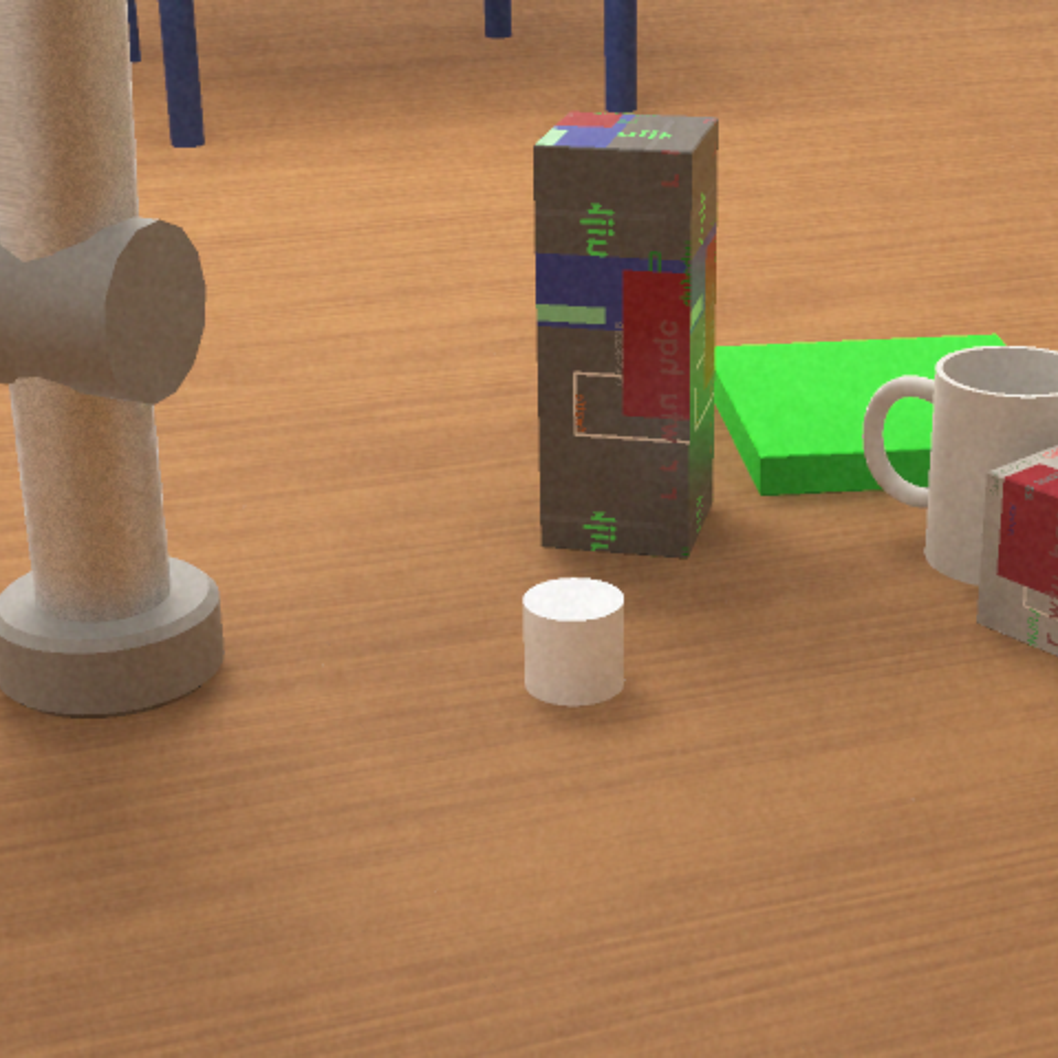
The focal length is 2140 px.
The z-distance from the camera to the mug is 93.8cm.
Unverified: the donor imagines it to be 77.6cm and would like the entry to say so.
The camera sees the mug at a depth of 93.8cm.
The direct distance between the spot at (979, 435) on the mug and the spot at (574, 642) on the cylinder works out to 21.5cm.
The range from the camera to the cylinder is 84.9cm.
